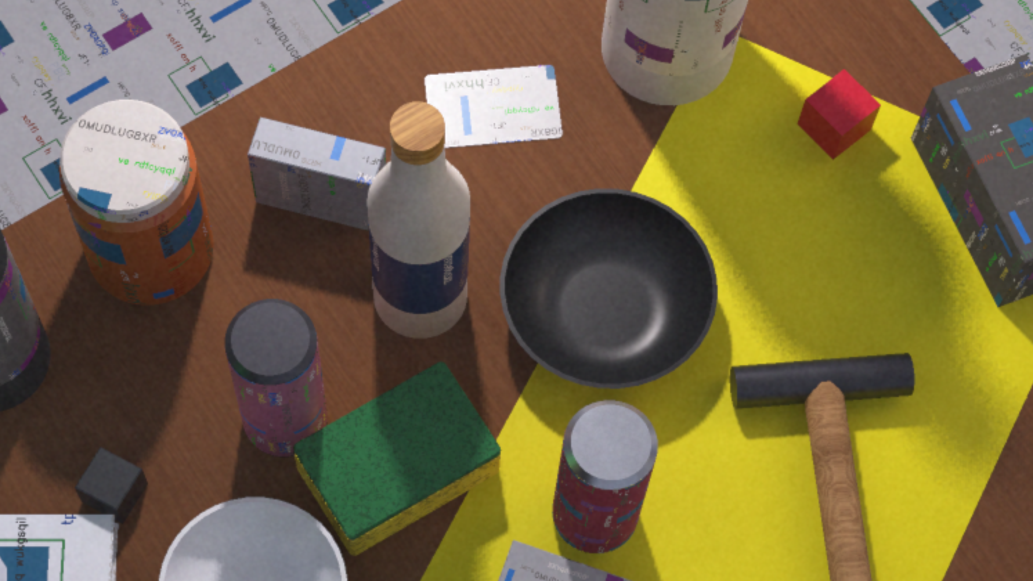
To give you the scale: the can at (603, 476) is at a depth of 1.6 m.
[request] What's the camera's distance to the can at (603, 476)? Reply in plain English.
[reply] From what you told me, 1.6 m.
